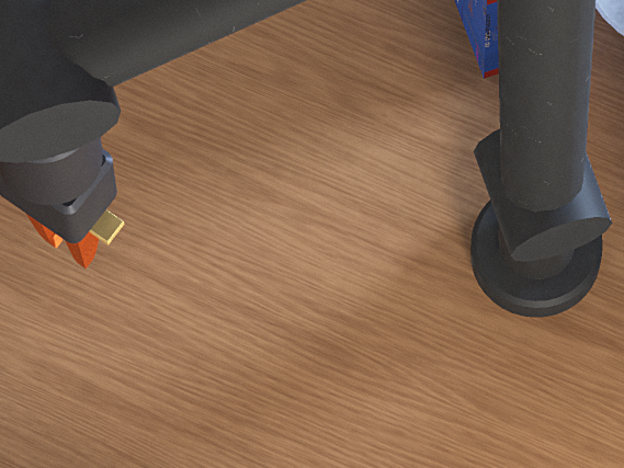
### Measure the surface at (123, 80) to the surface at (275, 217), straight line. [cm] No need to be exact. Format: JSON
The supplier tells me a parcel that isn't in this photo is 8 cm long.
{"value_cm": 71}

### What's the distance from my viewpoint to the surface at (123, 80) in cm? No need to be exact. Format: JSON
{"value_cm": 161}

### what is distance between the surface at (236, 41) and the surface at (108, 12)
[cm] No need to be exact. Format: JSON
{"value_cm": 77}

